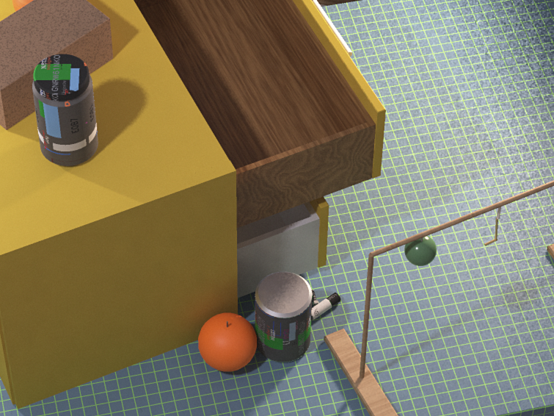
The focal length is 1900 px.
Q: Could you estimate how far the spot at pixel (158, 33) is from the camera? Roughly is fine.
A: about 2.7 meters
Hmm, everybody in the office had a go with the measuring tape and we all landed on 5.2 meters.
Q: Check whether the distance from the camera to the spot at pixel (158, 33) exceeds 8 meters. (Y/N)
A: N
